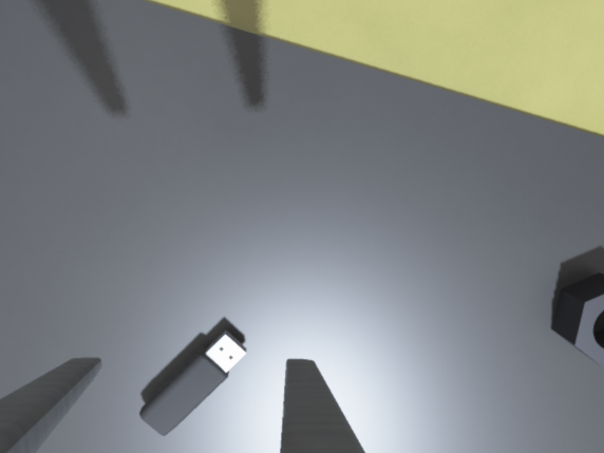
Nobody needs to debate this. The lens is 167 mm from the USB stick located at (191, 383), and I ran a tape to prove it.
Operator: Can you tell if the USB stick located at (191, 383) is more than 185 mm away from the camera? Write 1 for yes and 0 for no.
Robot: 0
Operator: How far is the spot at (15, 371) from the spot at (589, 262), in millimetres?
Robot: 208 mm
